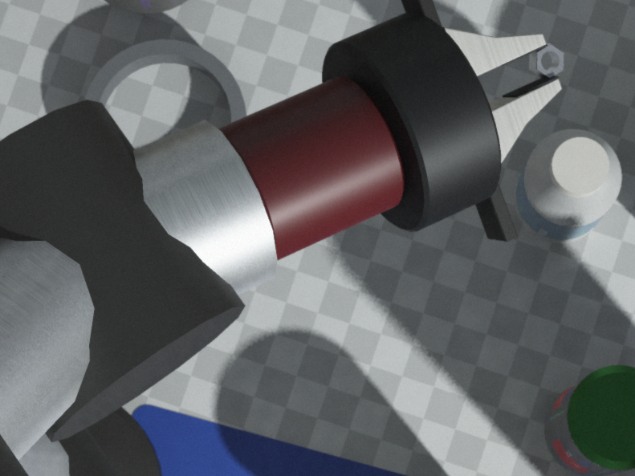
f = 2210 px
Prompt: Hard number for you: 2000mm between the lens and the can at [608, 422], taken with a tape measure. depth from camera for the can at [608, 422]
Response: 2000mm

